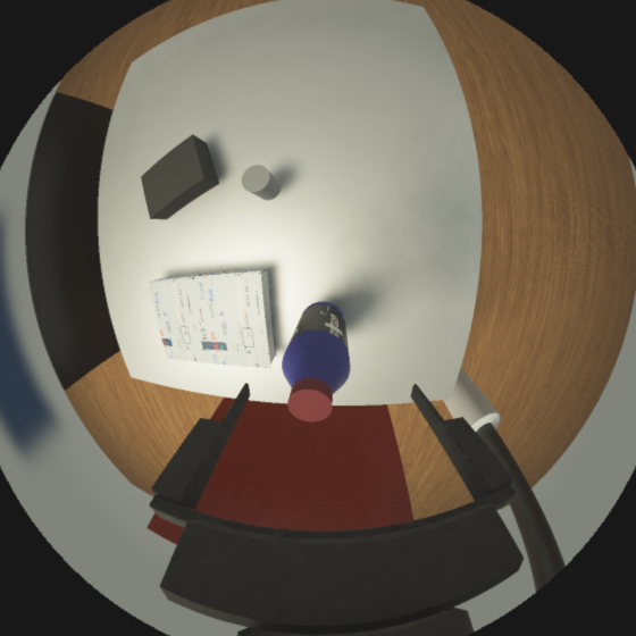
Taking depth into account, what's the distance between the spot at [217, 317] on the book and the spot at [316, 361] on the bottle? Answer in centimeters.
16

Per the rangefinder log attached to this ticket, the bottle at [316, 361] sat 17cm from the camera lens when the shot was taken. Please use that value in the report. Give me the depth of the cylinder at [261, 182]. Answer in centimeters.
20

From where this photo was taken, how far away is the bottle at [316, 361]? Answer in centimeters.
17

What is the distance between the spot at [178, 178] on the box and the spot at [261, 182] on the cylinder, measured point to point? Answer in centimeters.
13

